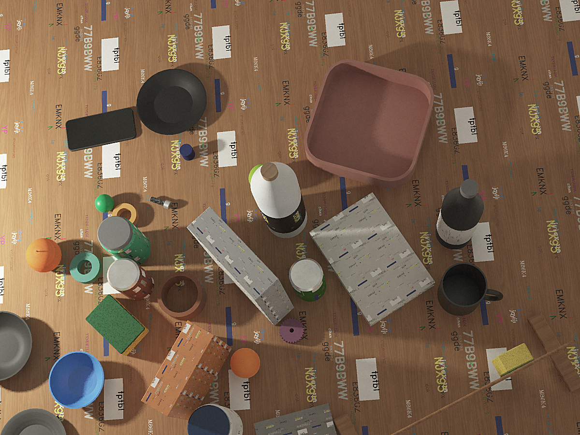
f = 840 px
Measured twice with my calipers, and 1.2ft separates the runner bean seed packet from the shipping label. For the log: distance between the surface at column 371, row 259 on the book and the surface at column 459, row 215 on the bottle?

Approx. 0.8ft.

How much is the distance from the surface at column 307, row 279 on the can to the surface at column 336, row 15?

Approx. 2.1ft.

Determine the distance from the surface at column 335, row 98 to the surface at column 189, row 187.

Approx. 1.2ft.

